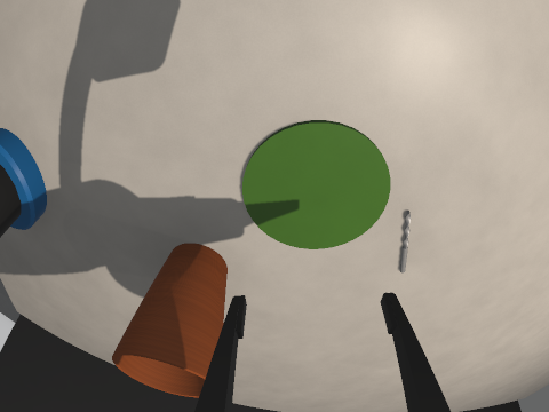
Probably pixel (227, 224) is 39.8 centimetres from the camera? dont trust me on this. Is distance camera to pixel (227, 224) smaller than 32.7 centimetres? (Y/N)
Y

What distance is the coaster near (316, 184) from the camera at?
Approximately 15.8 centimetres

